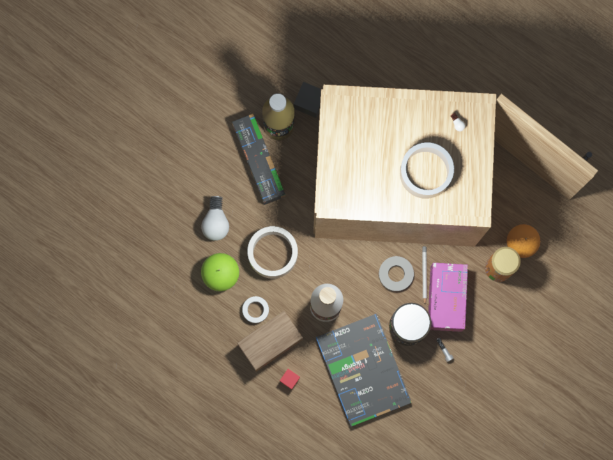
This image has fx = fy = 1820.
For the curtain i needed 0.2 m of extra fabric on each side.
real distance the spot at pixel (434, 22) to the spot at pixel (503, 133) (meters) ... 0.29
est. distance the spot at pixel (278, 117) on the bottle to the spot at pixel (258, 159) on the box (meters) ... 0.15
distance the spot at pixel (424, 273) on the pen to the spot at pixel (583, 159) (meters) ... 0.43
